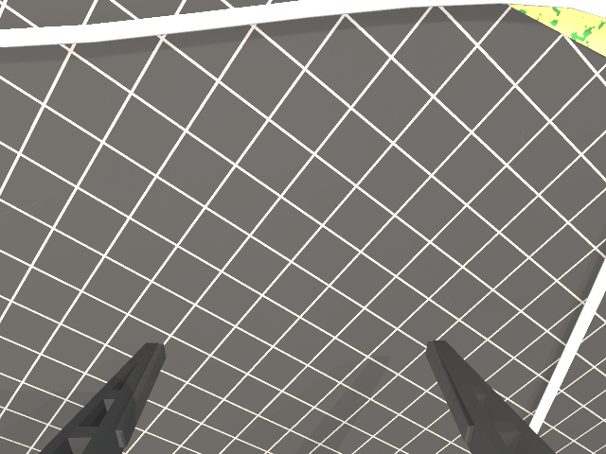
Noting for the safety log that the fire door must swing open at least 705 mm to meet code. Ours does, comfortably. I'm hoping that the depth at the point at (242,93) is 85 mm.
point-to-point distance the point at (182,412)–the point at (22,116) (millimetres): 115
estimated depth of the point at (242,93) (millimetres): 101
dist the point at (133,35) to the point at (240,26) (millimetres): 25
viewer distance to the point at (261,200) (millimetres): 114
